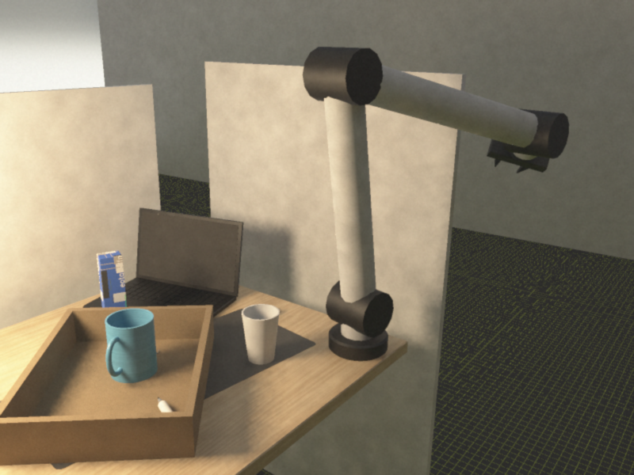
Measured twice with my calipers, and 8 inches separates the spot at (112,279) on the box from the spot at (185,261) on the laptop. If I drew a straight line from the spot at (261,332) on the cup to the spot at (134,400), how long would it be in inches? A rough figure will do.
8 inches
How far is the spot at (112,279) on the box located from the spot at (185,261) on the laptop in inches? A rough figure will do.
8 inches
